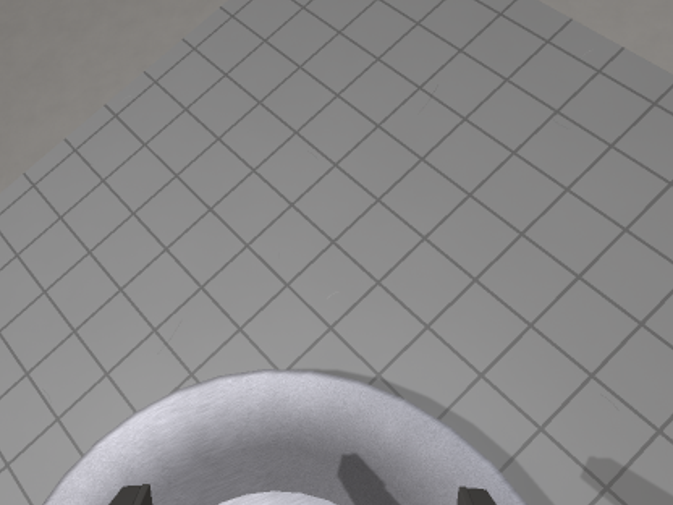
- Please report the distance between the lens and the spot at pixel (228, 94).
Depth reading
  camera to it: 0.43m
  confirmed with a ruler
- 0.43m
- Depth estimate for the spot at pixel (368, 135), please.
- roughly 0.396m
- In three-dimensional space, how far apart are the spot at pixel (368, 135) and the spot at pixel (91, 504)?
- roughly 0.296m
